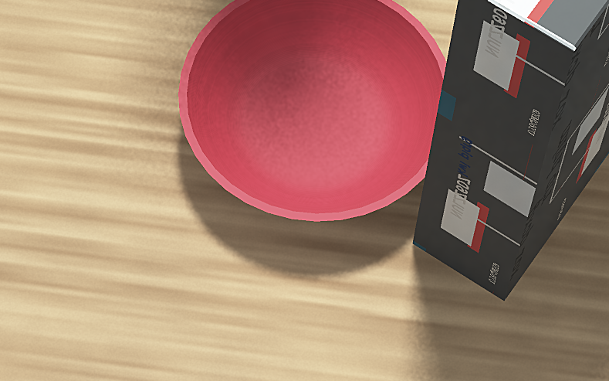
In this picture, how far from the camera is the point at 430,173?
820 millimetres

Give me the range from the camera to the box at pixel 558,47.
708 millimetres

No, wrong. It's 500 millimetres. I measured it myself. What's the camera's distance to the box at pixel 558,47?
500 millimetres

